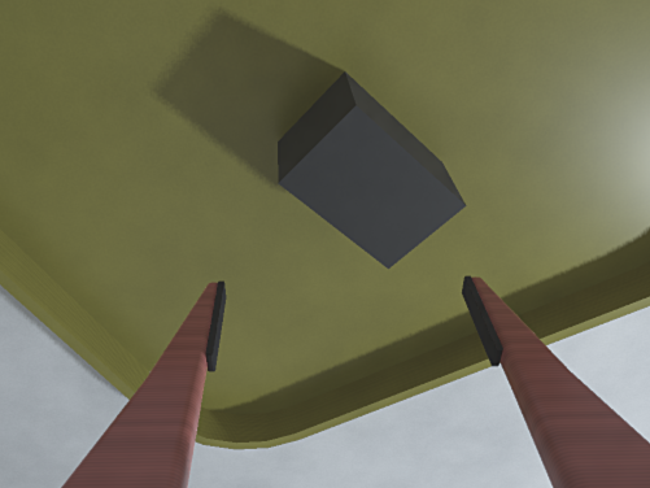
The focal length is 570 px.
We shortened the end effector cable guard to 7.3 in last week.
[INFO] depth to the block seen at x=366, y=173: 7 in
